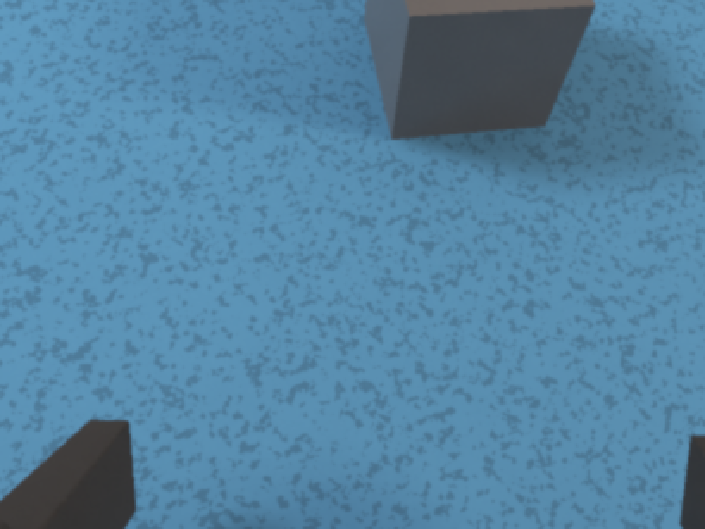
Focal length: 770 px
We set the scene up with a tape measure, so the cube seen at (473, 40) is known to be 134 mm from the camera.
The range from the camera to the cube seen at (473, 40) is 134 mm.
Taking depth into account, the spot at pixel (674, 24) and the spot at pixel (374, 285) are 101 mm apart.
